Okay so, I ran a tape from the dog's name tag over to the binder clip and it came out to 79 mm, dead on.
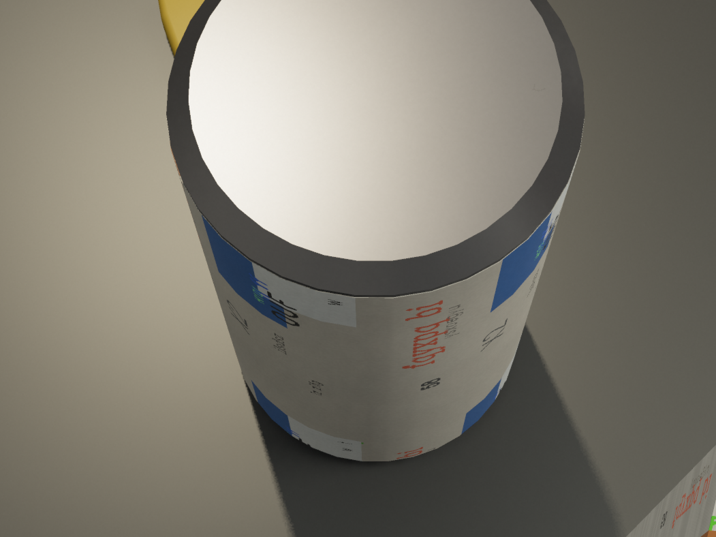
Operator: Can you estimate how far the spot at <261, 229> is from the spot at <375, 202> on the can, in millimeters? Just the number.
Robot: 18
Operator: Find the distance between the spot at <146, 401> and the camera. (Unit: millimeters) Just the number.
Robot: 329
